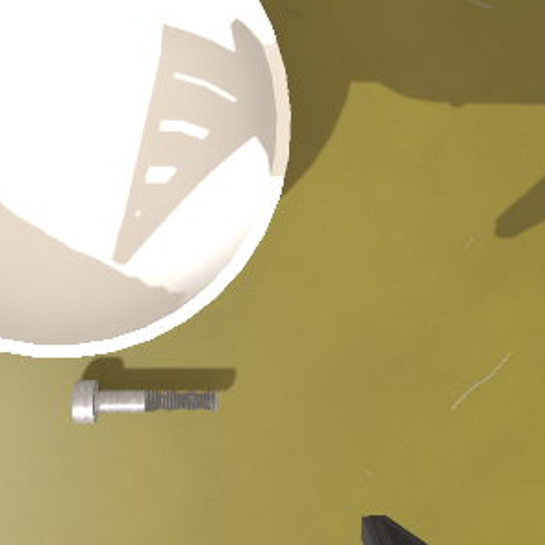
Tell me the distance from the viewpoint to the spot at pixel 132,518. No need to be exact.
21cm.
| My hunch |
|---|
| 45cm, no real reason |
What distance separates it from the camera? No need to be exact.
21cm.
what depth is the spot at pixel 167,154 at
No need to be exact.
18cm.
